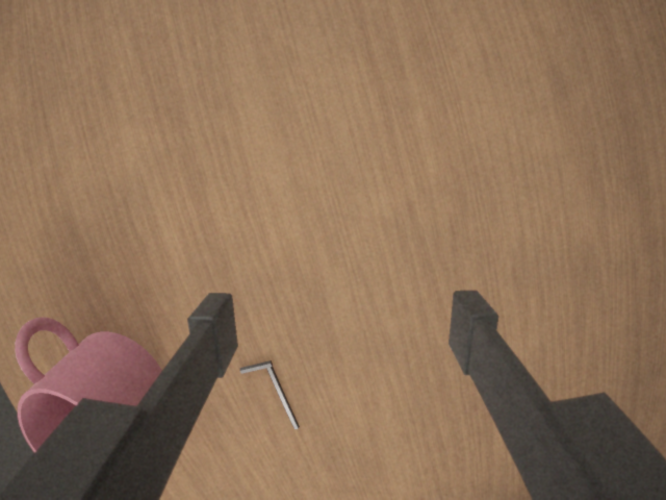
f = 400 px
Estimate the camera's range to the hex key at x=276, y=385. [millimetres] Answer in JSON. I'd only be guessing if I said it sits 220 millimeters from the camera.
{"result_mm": 283}

